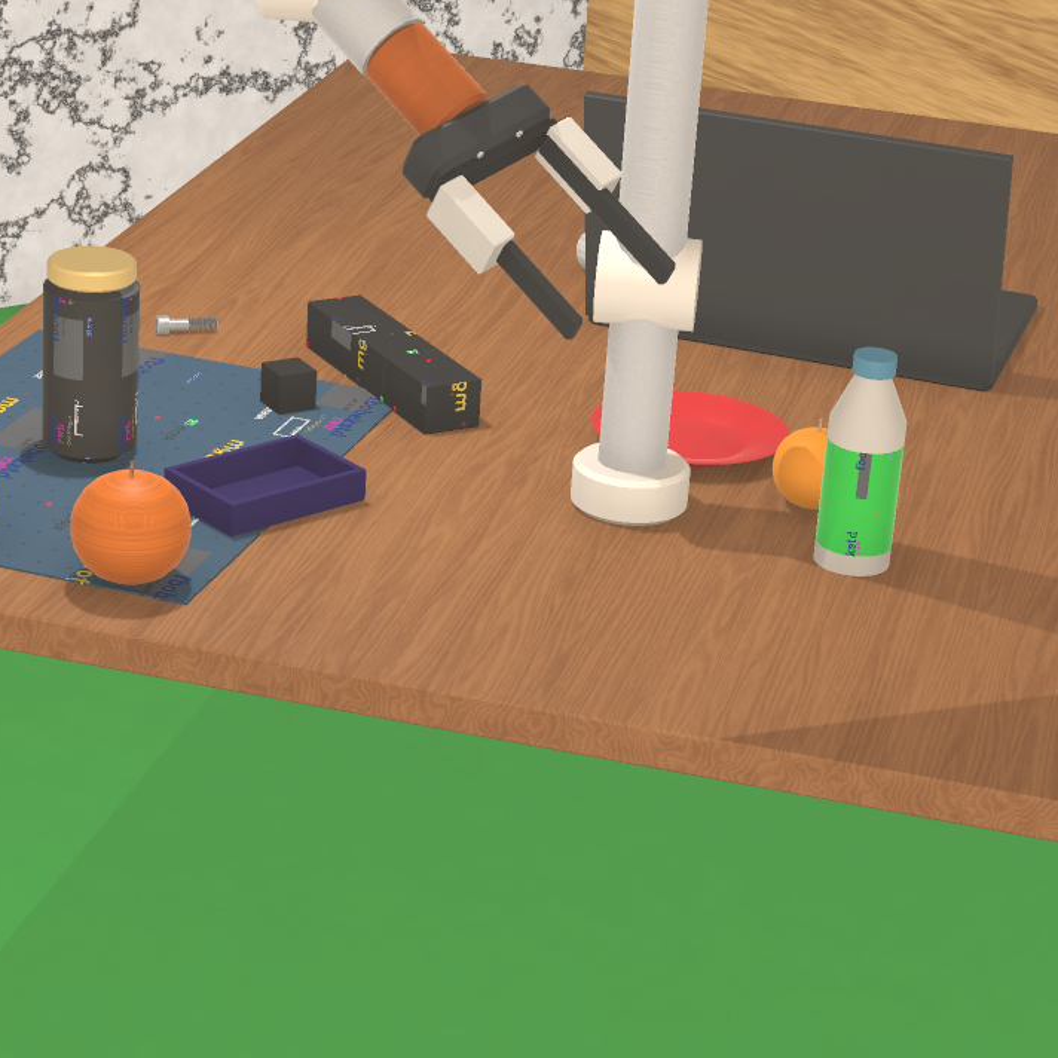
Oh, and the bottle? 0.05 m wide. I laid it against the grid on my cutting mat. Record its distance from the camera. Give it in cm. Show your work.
True size = 5.0 cm (your figure)
Edges: (824, 456), (901, 466)
Size in the image = √((901 − 824)² + (466 − 456)²) = 78 px
Focal length ≈ 3090 px
Depth = focal length × true size / size in the image = 3090 × 5.0 / 78 = 198.1 cm
